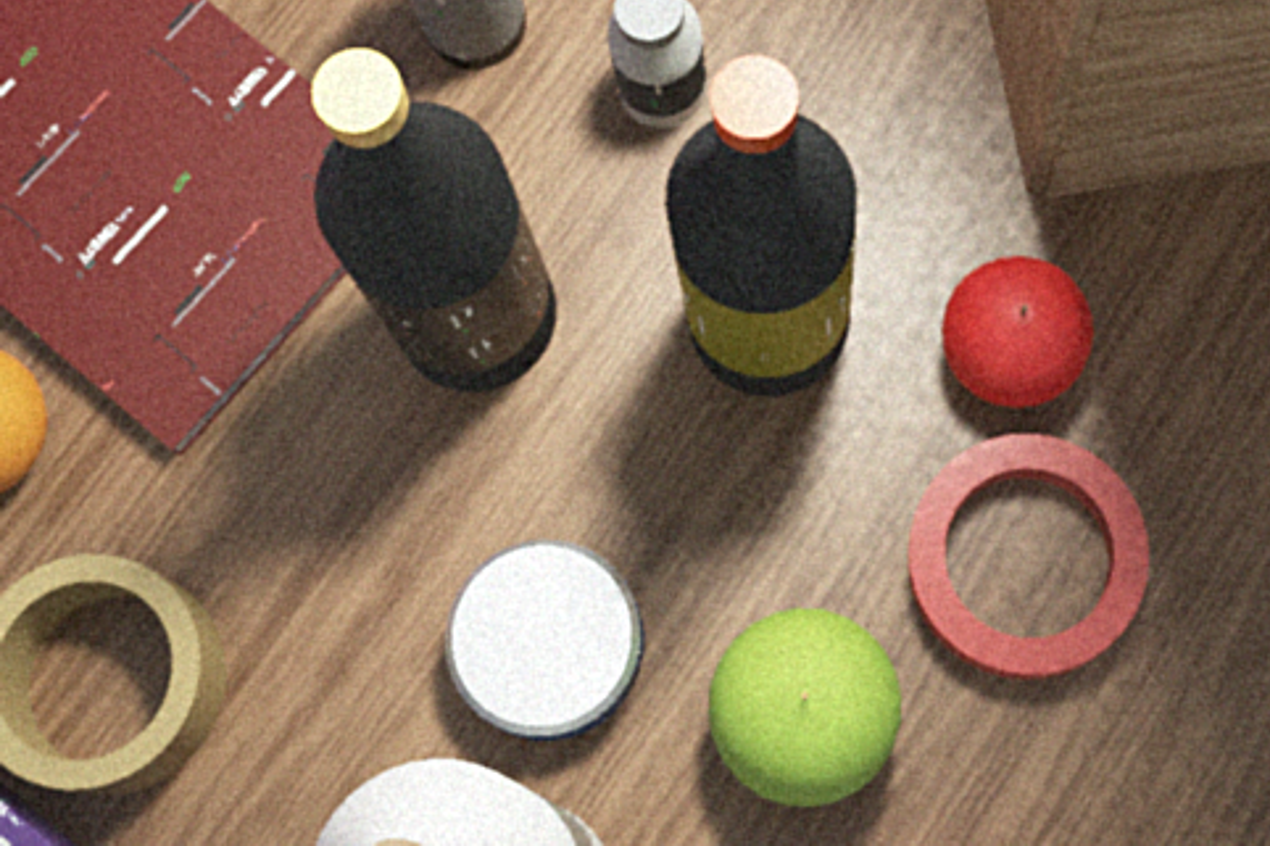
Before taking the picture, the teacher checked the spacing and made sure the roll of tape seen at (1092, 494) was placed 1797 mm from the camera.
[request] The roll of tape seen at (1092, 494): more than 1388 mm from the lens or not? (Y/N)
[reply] Y.
